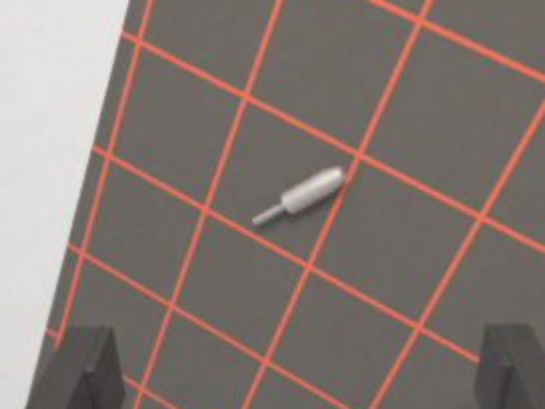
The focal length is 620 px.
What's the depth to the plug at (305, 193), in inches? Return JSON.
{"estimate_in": 9.5}
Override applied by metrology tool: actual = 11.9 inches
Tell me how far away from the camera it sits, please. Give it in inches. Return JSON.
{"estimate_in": 11.9}
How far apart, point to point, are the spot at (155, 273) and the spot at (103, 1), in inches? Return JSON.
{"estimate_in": 5.8}
